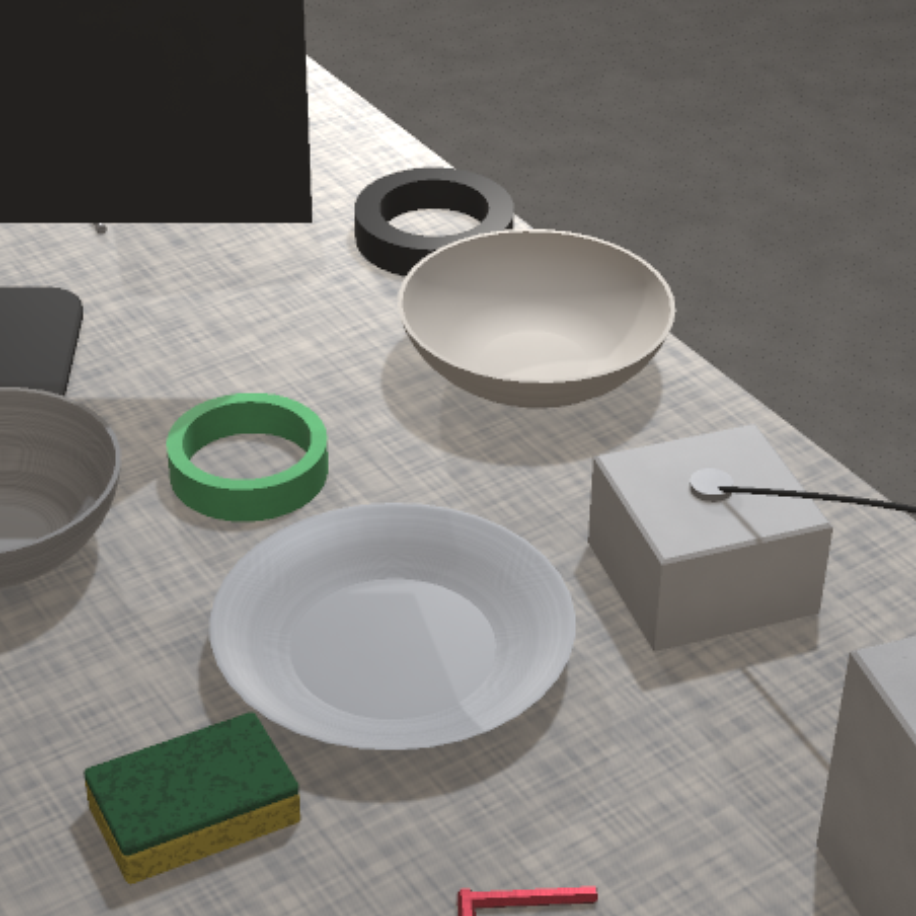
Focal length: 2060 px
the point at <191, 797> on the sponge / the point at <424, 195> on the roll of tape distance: 601 millimetres
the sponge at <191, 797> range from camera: 985 millimetres
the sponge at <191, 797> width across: 62 millimetres
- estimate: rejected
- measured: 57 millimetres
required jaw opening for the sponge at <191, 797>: 57 millimetres
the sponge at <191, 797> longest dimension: 85 millimetres
